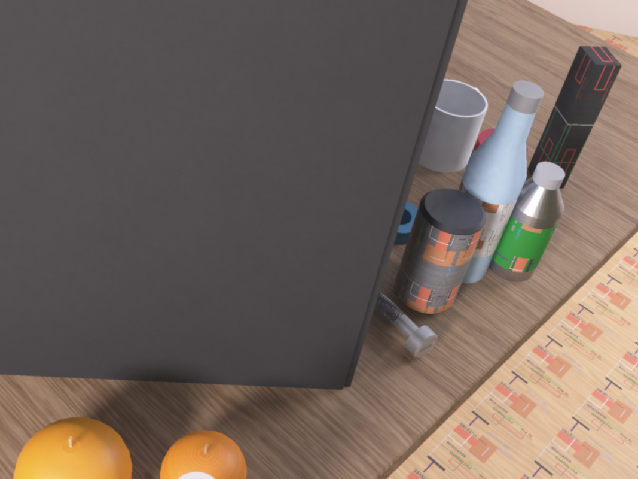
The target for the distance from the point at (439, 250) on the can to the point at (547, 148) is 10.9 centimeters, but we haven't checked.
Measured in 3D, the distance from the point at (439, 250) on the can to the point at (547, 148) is 31.5 centimeters.
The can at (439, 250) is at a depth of 75.9 centimeters.
